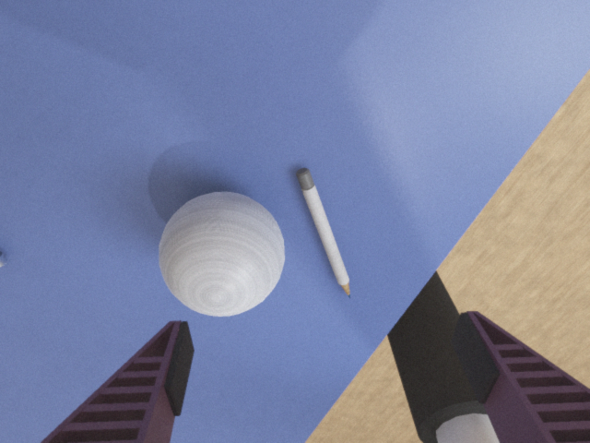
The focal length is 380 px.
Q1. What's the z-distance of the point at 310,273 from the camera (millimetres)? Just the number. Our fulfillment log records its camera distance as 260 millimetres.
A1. 260

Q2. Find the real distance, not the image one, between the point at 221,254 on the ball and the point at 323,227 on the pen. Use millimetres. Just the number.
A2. 77

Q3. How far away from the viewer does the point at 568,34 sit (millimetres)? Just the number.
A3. 180

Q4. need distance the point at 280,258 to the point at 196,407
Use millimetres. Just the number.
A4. 234

